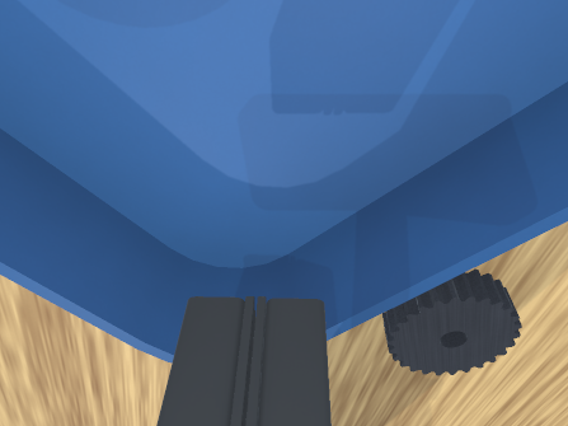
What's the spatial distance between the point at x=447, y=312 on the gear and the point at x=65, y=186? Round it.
approximately 14 cm
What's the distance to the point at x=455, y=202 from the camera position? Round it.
approximately 13 cm
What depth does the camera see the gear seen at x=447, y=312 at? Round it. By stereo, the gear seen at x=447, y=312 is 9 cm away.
9 cm
